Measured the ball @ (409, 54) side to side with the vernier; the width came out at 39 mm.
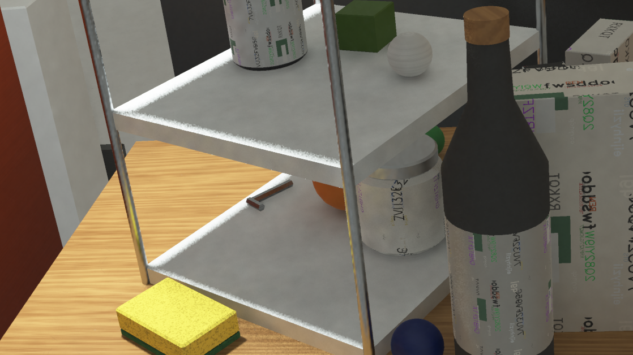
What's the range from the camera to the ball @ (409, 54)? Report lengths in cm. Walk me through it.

Actual size ≈ 3.9 cm (as stated)
Opposite edges: (387, 54), (432, 54)
Size in the image = 432 - 387 = 45 px
Focal length ≈ 1020 px
Distance = focal length · actual size / size in the image = 1020 · 3.9 / 45 = 88.4 cm
